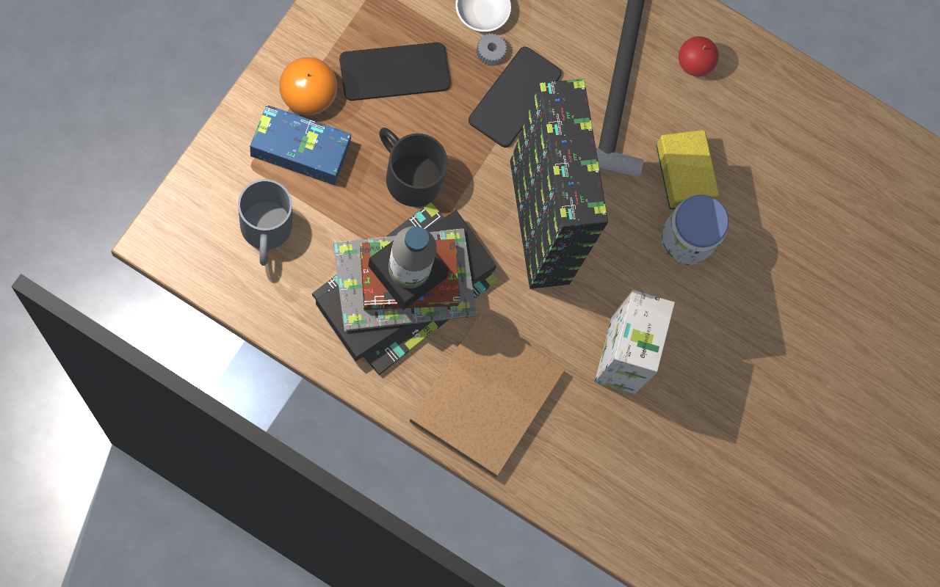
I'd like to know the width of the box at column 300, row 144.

About 0.08 m

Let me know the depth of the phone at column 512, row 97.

About 2.42 m

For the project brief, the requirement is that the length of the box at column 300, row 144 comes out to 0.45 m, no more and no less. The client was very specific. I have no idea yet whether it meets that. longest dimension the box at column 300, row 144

About 0.13 m

